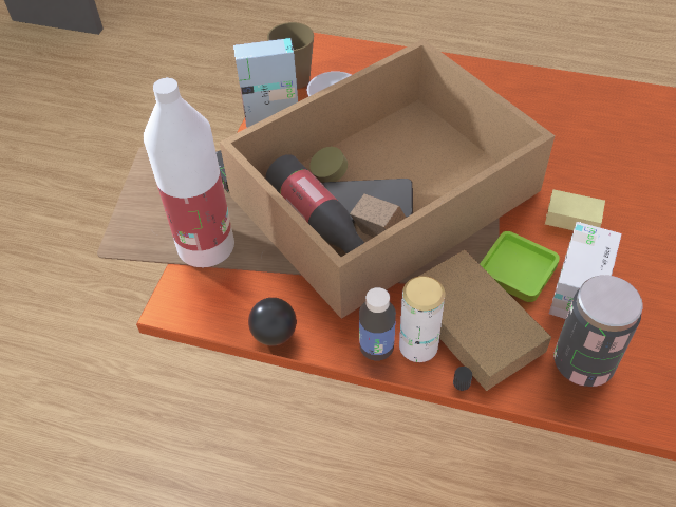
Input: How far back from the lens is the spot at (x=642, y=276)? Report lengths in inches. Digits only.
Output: 45.2
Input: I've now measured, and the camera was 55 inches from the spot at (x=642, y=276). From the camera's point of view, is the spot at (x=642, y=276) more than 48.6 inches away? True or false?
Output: True.
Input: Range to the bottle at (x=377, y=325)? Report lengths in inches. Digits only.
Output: 48.2
